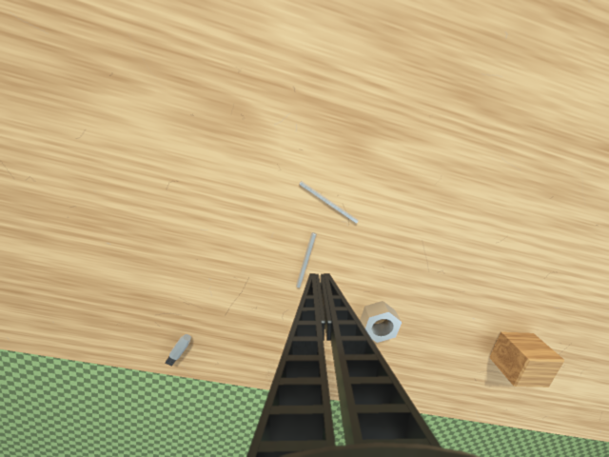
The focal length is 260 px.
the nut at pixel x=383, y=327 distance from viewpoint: 10 inches
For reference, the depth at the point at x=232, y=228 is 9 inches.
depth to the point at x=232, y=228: 9 inches
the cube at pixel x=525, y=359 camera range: 10 inches
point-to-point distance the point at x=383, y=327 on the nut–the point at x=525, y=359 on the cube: 5 inches
